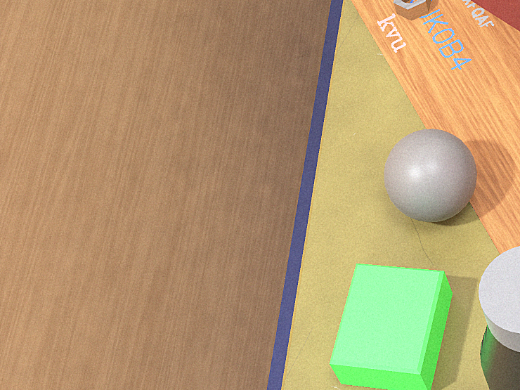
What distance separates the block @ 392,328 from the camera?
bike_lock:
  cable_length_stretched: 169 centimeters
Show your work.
Physical size ~ 4.1 cm
Edge pixels: (342, 316), (441, 338)
Size in the image = sqrt((441 - 342)**2 + (338 - 316)**2) = 101 px
Focal length ~ 1270 px
Distance = focal length * physical size / size in the image = 1270 * 4.1 / 101 = 51.6 cm
